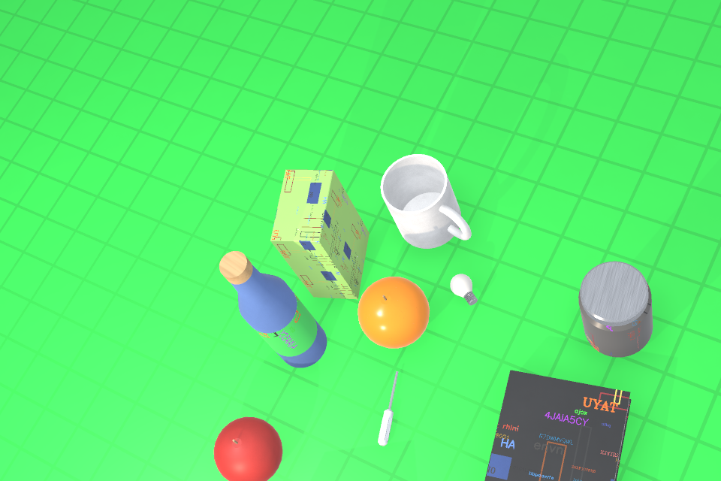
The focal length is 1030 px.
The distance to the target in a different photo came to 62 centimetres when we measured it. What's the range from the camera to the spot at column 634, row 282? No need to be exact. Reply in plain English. The camera sees the spot at column 634, row 282 at a depth of 106 centimetres.
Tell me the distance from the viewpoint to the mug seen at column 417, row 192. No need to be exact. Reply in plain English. Relative to the camera, the mug seen at column 417, row 192 sits at a depth of 129 centimetres.
